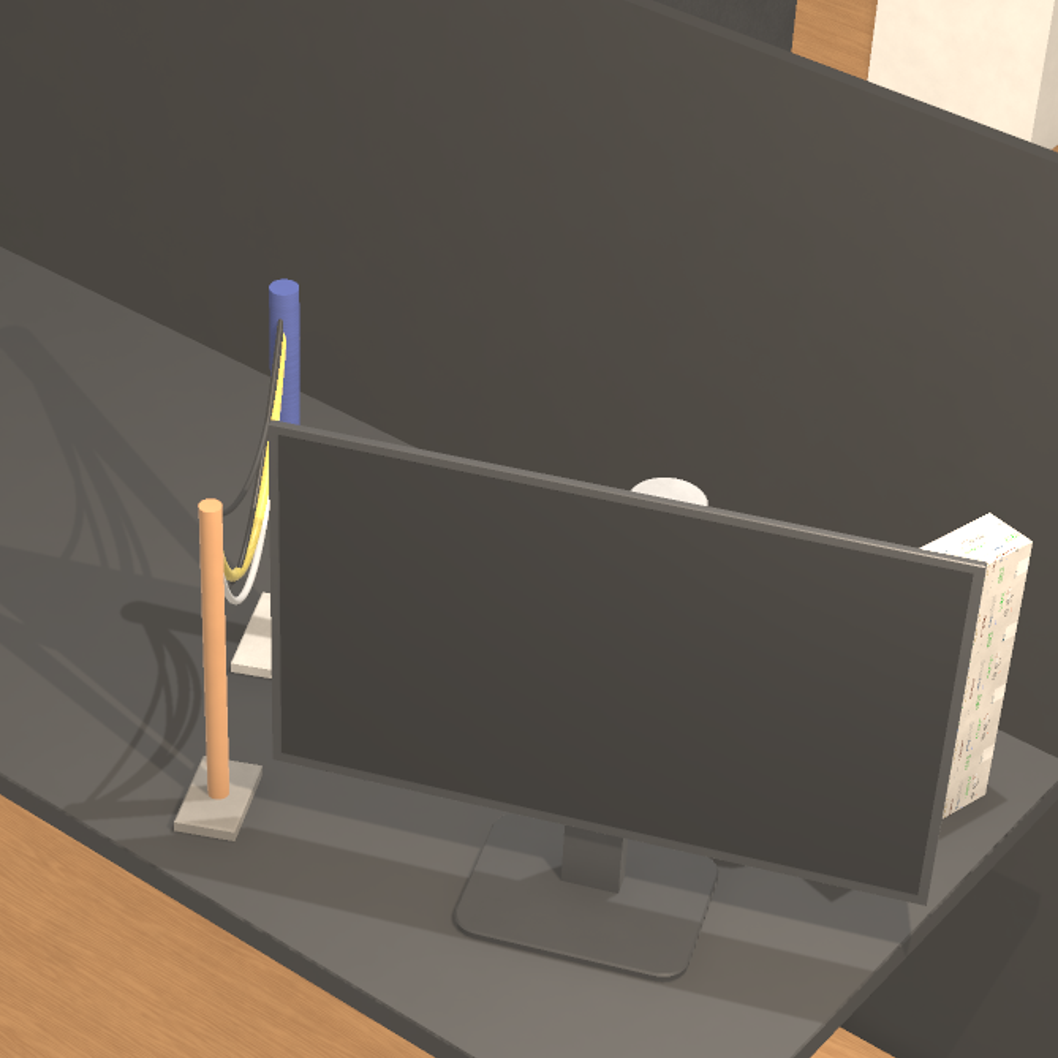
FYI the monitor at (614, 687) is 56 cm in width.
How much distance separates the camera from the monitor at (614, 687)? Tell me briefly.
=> 237 cm from the camera.
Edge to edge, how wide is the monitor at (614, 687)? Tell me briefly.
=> 56 cm wide.
